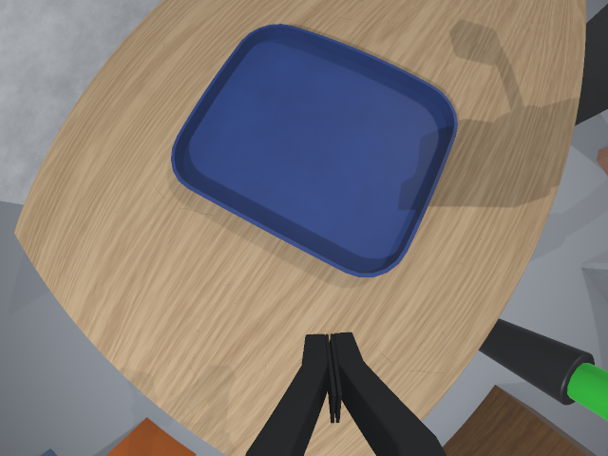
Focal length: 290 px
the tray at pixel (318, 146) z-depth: 31cm
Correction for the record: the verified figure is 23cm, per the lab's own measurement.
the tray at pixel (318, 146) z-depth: 23cm
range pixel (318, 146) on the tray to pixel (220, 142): 8cm
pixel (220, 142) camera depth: 23cm
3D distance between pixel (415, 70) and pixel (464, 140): 8cm
